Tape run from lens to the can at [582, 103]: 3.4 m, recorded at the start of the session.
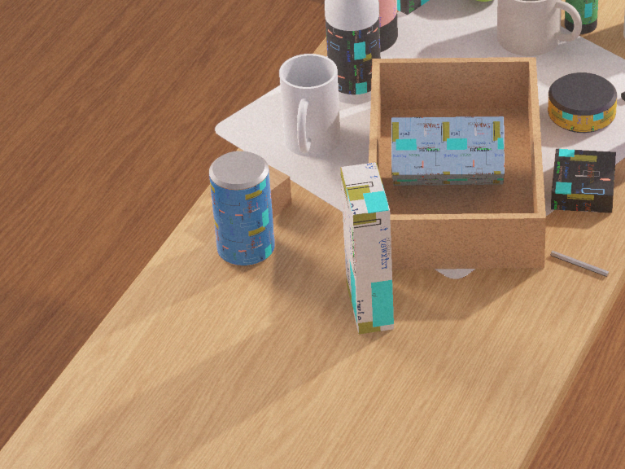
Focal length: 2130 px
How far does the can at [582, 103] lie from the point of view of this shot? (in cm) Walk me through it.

Distance = 340.0 cm (as stated)
Answer: 340.0 cm
